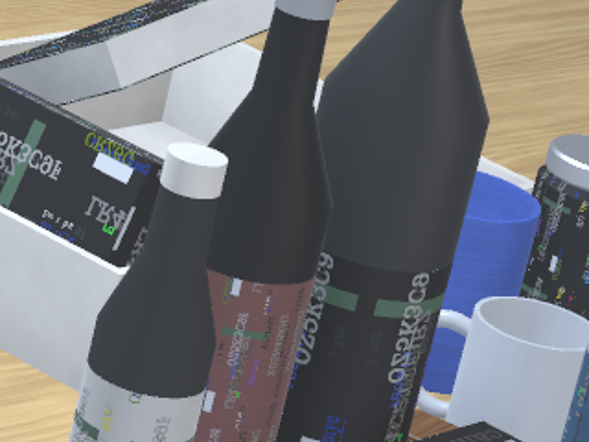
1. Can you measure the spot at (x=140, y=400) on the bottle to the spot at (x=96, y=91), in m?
about 0.45 meters
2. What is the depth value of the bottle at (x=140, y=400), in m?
about 2.08 meters
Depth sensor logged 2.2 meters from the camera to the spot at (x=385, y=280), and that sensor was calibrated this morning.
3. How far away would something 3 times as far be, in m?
6.6 meters
